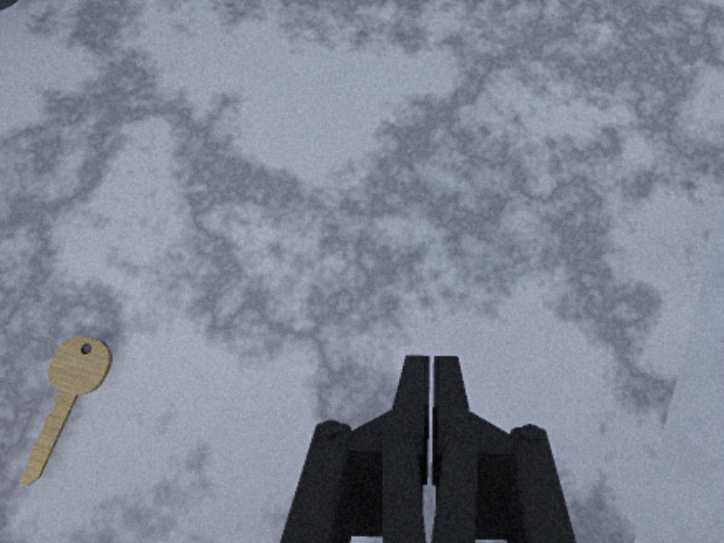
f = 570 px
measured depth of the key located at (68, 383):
9 in
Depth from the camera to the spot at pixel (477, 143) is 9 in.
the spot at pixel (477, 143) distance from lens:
9 in
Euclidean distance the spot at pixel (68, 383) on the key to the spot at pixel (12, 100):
5 in
